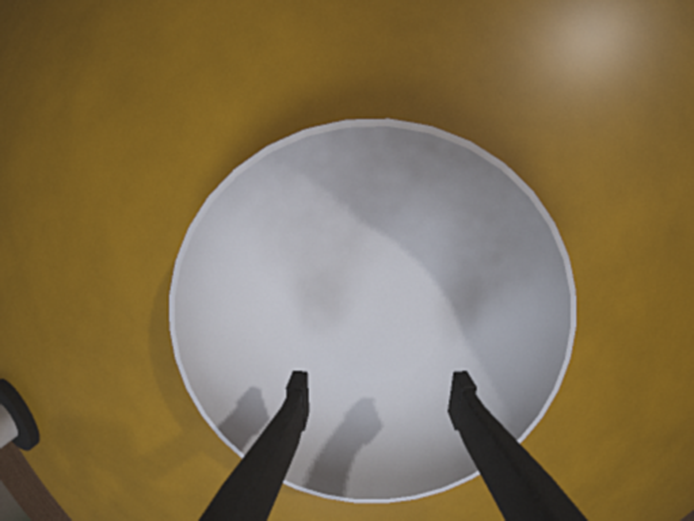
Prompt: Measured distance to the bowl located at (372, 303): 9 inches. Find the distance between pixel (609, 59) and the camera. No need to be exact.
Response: 7 inches

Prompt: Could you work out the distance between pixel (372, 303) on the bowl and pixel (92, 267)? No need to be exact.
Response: 10 inches

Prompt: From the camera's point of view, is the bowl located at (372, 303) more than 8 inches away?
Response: yes

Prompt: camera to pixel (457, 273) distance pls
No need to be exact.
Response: 9 inches

